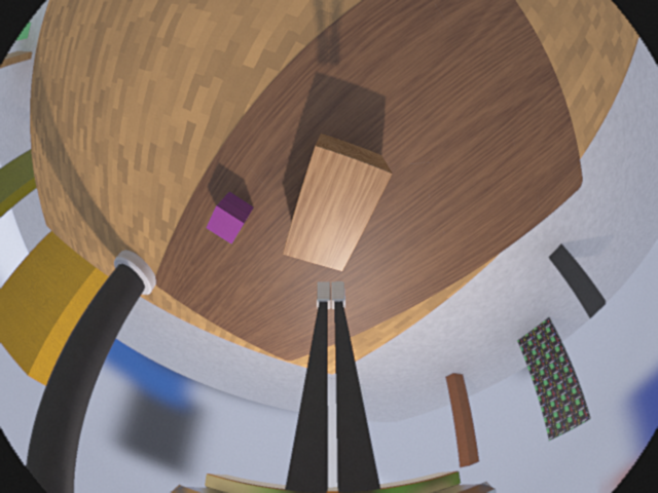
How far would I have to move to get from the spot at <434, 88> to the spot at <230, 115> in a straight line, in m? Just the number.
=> 0.183
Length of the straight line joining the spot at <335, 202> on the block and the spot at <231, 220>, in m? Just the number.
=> 0.104
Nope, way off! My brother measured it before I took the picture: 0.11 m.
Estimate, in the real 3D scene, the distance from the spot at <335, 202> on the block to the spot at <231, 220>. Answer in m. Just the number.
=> 0.11
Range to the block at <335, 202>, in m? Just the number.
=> 0.185
